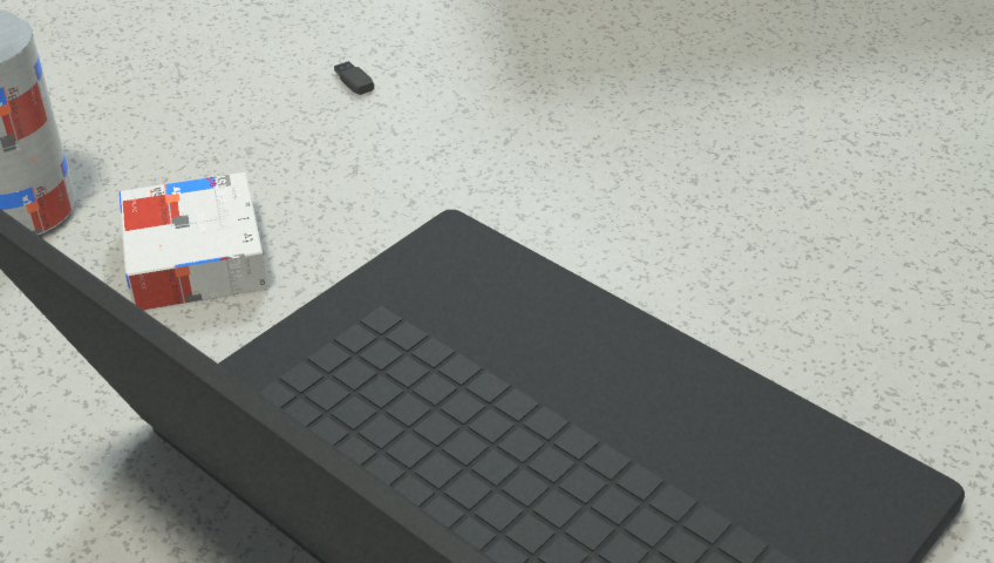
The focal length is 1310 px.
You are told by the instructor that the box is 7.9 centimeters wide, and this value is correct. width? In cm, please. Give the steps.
Real size ≈ 7.9 cm (your figure)
Answer: 7.9 cm
